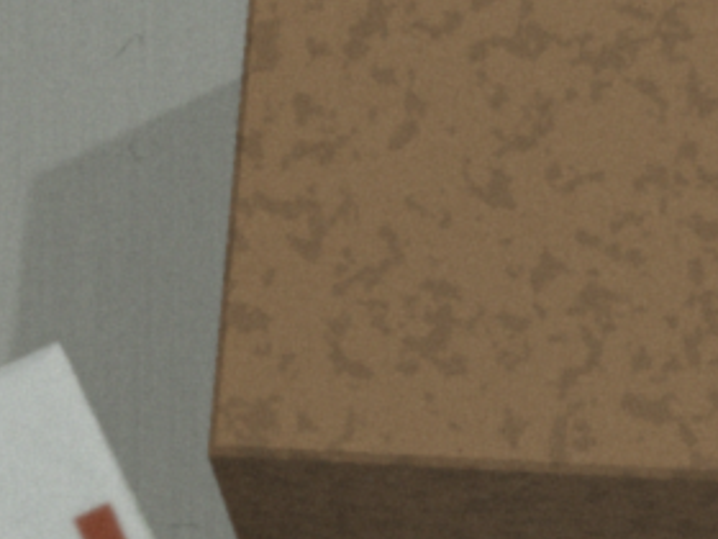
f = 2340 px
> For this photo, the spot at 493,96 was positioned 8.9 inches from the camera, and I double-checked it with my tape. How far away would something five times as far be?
44.5 inches
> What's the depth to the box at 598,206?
8.7 inches
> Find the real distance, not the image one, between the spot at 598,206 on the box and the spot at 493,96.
0.6 inches
